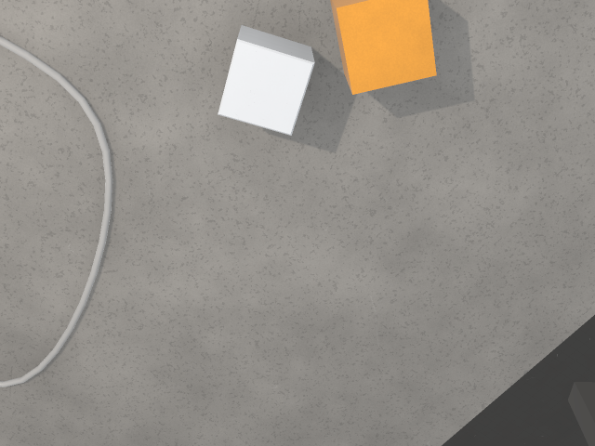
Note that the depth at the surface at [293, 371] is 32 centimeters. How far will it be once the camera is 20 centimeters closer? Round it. 12 centimeters
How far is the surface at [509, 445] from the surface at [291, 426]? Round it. 100 centimeters
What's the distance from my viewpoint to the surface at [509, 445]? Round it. 119 centimeters
